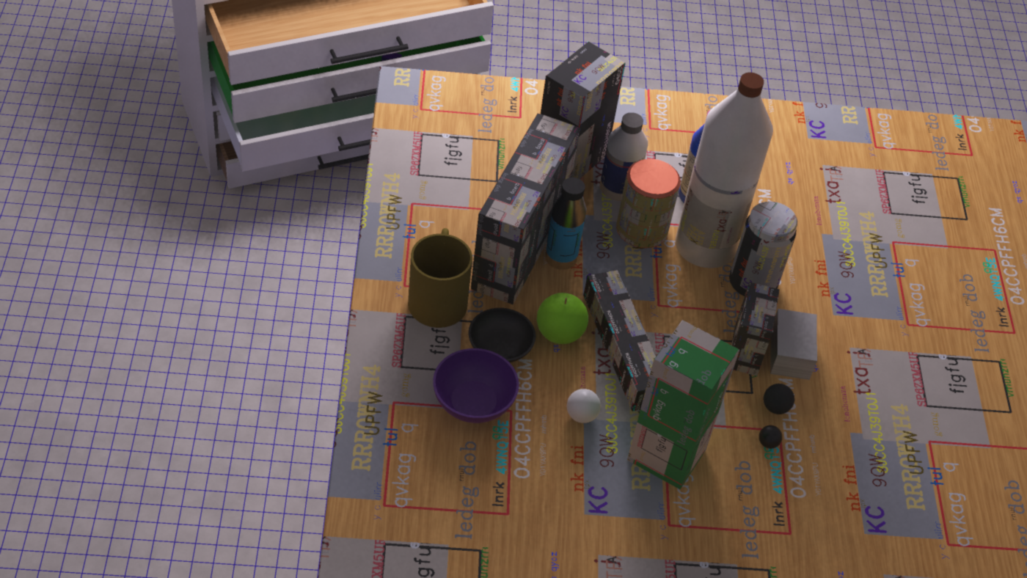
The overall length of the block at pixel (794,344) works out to 0.09 meters.
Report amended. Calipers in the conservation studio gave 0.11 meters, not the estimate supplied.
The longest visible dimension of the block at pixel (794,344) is 0.11 meters.
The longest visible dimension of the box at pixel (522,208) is 0.31 meters.
